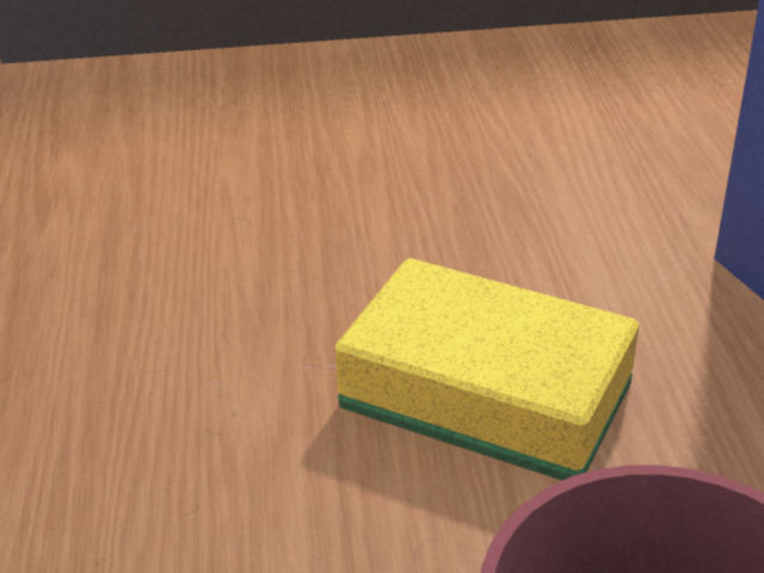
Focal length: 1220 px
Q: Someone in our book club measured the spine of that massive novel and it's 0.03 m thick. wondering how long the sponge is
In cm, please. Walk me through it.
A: Distance from the camera ~ 43.9 cm
Edges: (355, 322), (619, 406)
Apparent size = sqrt((619 - 355)**2 + (406 - 322)**2) = 277 px
True size = distance from the camera * apparent size / focal length = 43.9 * 277 / 1220 = 10.0 cm
